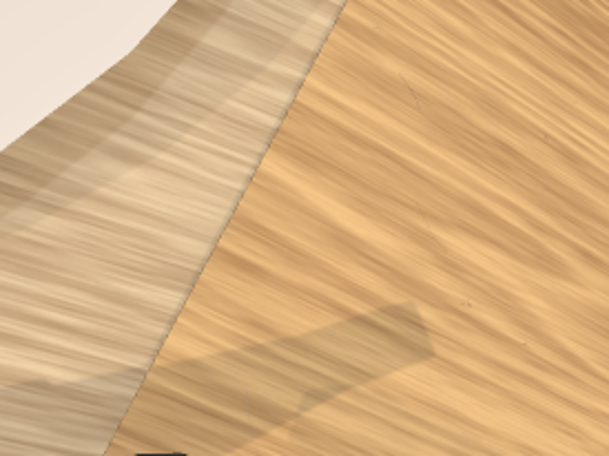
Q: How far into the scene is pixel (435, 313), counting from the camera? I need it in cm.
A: 15 centimetres
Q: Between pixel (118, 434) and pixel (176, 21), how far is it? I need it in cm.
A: 6.8 centimetres
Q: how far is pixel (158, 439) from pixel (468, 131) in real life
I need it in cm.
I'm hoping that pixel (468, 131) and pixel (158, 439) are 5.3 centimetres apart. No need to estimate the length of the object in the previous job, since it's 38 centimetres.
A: 7.6 centimetres
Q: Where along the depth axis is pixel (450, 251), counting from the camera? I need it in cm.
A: 15 centimetres
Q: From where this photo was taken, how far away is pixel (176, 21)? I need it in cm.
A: 13.9 centimetres
